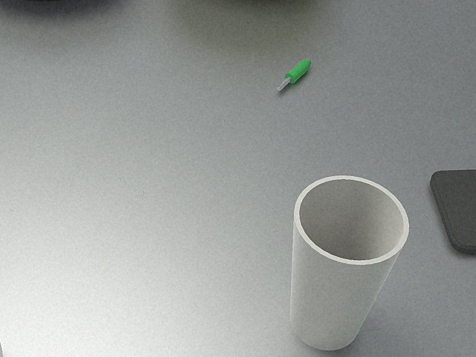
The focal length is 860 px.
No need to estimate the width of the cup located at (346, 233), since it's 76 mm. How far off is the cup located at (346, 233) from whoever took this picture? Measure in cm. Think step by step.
Actual size = 7.6 cm (as stated)
Endpoints: (292, 261), (393, 265)
Size in pixels = sqrt((393 - 292)^2 + (265 - 261)^2) = 101 px
Depth = focal length * actual size / size in pixels = 860 * 7.6 / 101 = 64.7 cm
